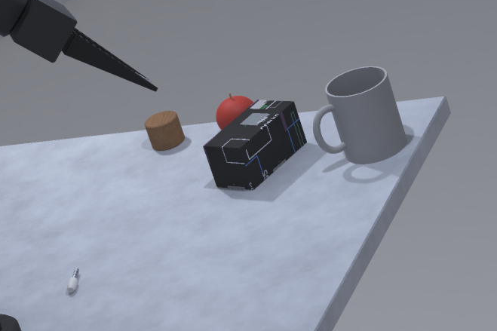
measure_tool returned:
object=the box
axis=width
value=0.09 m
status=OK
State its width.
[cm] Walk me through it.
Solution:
Real span = 9.0 cm (as stated)
No estimate is needed, so the answer is 9.0 cm.
